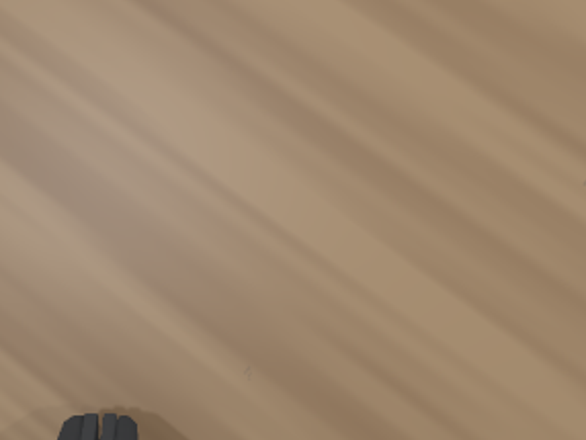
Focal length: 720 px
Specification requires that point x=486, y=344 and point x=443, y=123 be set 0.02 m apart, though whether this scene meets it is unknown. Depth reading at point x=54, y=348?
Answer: Point x=54, y=348 sits about 0.1 m away.
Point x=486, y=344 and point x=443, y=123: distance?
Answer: It comes to 0.03 m.
